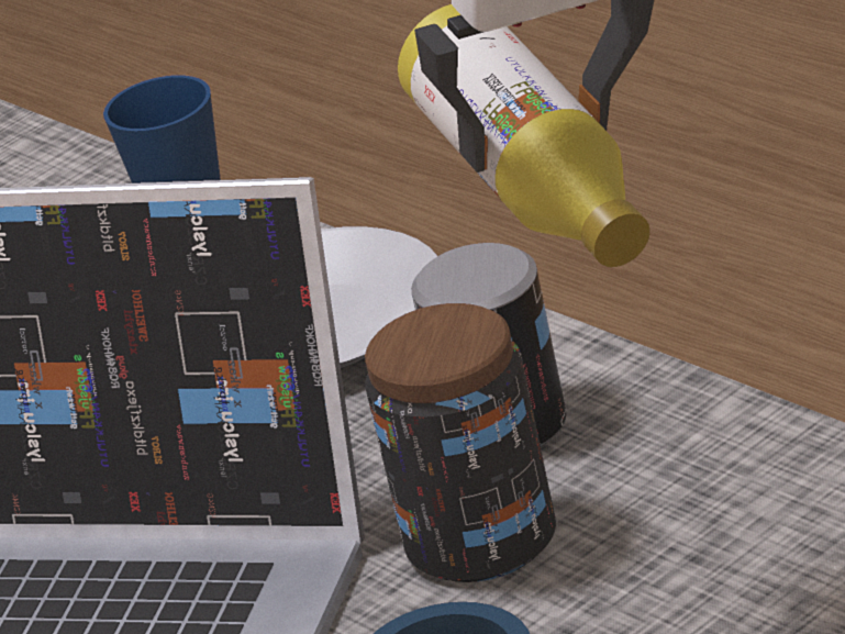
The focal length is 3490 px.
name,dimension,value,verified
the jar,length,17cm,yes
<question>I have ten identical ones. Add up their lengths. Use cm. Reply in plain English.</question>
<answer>That comes to 170cm.</answer>
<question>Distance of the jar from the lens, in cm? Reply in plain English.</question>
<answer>Depth: 208cm.</answer>
